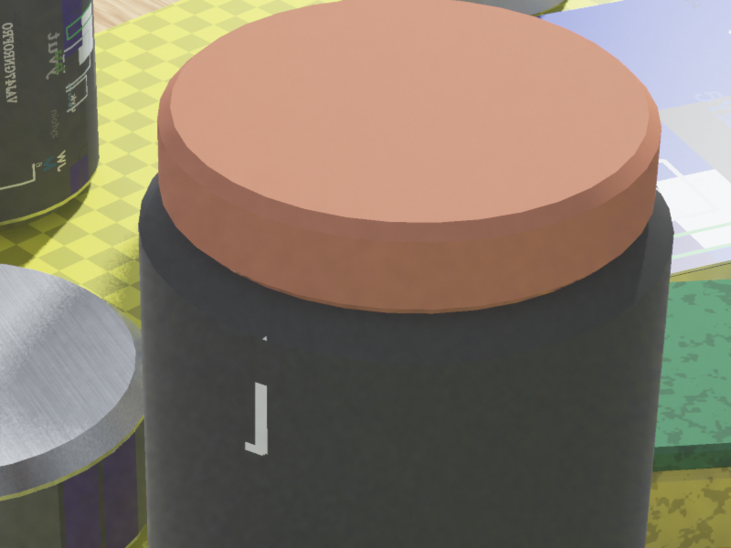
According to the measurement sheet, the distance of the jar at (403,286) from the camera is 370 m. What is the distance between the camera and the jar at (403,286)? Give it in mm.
That 370 m doesn't fit this picture. I'd estimate 370 millimetres.
